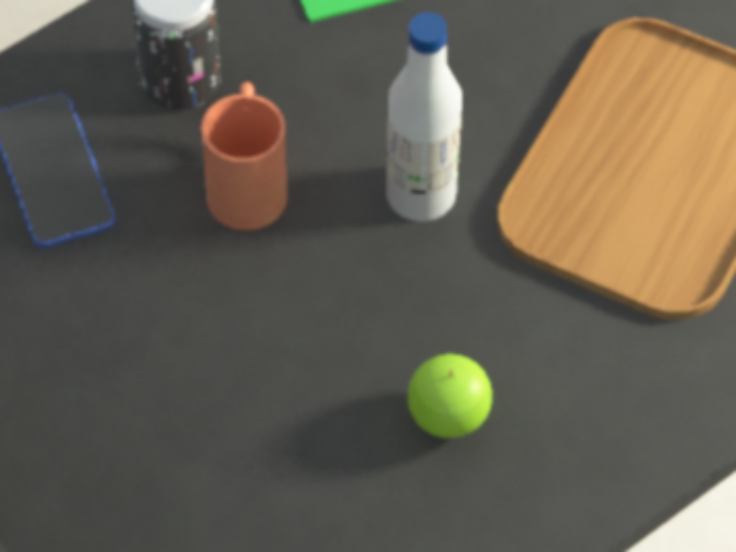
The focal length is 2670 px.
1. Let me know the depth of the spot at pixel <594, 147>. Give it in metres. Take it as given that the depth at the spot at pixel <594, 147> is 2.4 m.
2.4 m.
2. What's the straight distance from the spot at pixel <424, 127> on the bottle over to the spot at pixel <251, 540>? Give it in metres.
0.38 m.
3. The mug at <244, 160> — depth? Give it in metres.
2.27 m.
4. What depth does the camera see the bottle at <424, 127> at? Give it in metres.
2.24 m.
